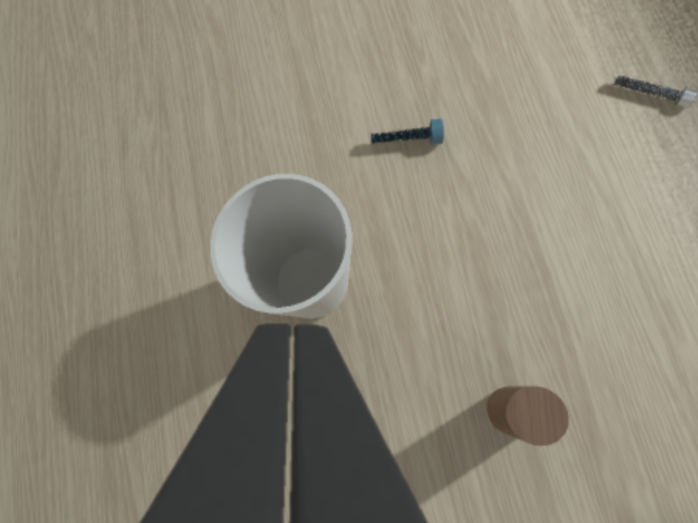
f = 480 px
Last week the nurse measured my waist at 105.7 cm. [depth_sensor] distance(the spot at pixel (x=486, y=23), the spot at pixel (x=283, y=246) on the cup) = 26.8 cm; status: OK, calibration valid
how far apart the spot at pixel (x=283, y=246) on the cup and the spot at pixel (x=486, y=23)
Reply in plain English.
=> The spot at pixel (x=283, y=246) on the cup and the spot at pixel (x=486, y=23) are 26.8 cm apart.
